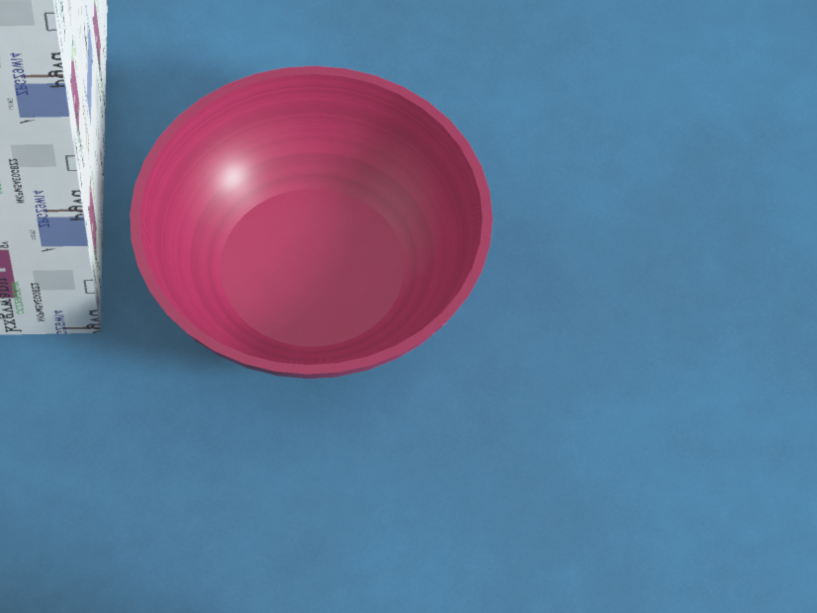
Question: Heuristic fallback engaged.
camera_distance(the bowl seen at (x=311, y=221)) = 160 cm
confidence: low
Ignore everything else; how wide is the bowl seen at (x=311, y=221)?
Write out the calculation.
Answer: Distance from the camera ≈ 89.0 cm
Edges: (131, 222), (492, 222)
Apparent size = 492 − 131 = 361 px
Focal length ≈ 3070 px
Real size = distance from the camera × apparent size ÷ focal length = 89.0 × 361 ÷ 3070 = 10.5 cm
